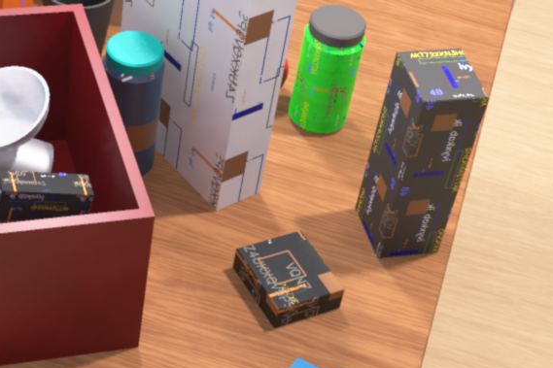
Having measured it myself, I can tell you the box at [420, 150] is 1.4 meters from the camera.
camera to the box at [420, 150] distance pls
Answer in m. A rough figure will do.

1.4 meters

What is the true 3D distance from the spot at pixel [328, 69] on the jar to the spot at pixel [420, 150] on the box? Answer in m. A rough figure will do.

~0.2 meters

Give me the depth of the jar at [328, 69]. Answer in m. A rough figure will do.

~1.6 meters

